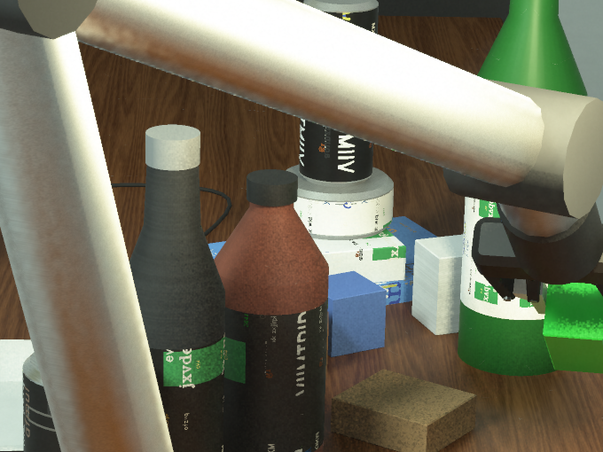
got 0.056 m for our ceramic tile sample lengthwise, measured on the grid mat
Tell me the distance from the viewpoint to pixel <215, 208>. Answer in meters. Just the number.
1.915
